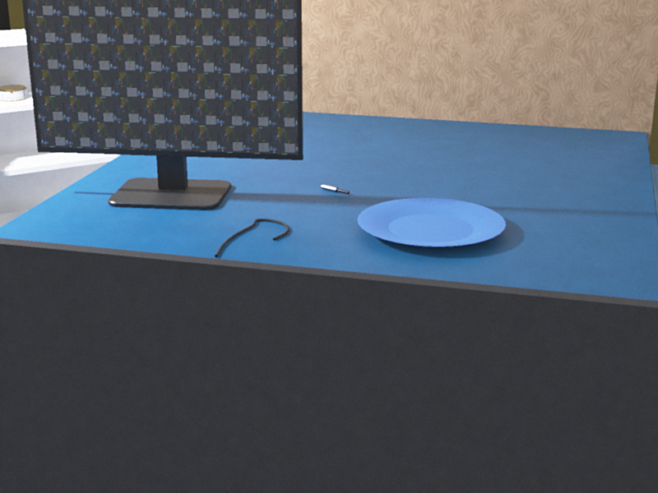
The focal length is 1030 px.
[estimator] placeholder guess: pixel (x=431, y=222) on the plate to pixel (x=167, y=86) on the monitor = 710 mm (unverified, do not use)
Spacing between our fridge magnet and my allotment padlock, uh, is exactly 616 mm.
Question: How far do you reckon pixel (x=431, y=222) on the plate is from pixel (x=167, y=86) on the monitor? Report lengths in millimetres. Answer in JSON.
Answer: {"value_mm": 570}

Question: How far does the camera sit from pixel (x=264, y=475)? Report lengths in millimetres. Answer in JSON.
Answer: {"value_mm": 1371}

